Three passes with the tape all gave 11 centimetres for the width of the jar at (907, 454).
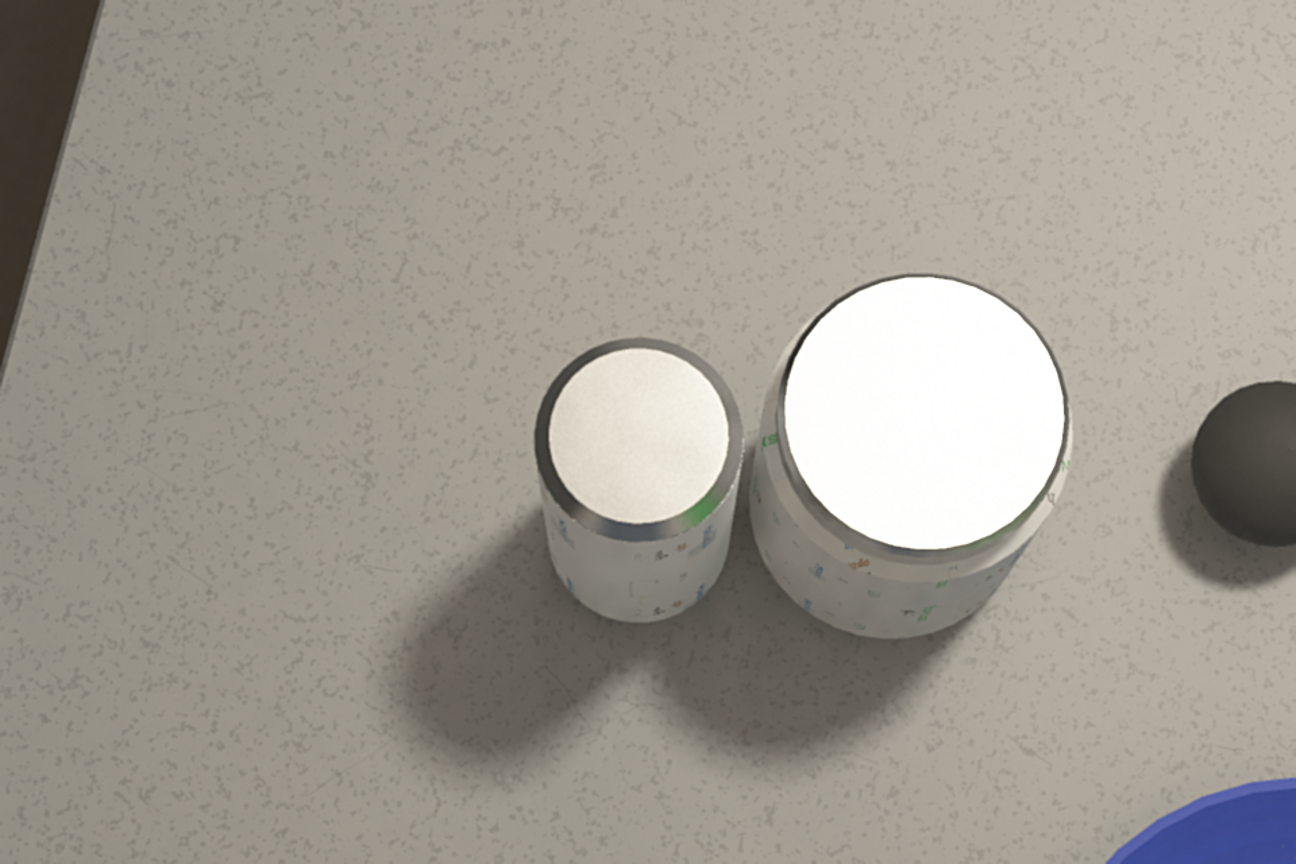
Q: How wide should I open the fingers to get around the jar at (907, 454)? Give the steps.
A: Physical size ≈ 11.0 cm (from the question)
No estimate is needed, so the answer is 11.0 cm.
